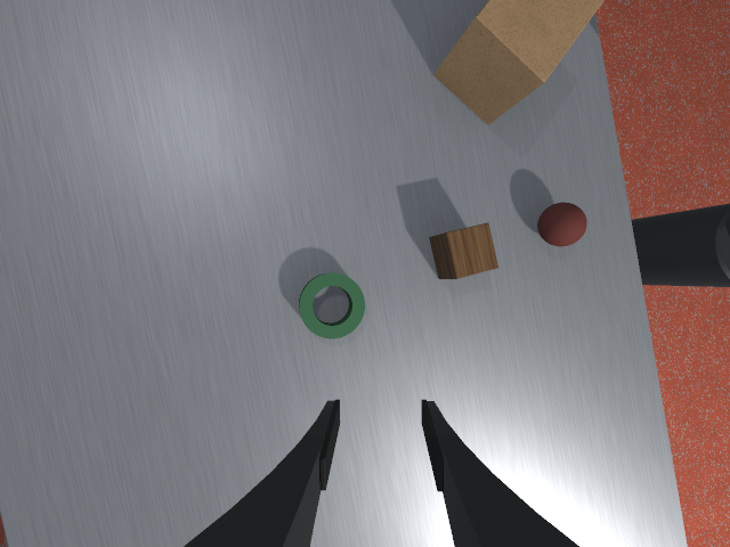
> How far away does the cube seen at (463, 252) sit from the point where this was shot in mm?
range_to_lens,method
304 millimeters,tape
304 millimeters.
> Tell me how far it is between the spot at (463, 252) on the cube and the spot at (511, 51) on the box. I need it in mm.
147 millimeters.
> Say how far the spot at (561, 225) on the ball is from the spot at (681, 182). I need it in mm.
1345 millimeters.
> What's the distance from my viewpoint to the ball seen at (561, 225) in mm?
325 millimeters.
